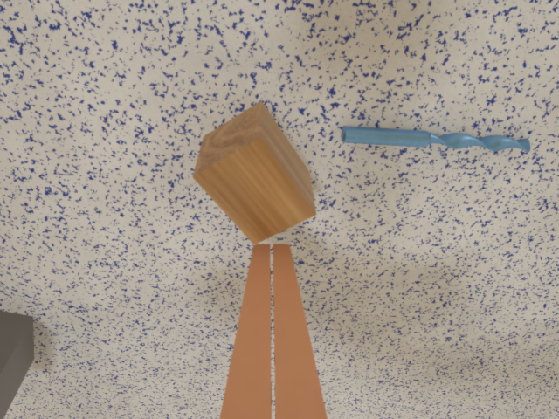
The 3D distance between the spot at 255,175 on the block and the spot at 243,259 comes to 8 cm.
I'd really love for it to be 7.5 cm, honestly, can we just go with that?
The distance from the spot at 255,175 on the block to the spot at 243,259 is 8 cm.
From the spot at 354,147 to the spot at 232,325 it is 13.7 cm.
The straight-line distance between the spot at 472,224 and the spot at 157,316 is 18.3 cm.
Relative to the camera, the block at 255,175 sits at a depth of 13.8 cm.
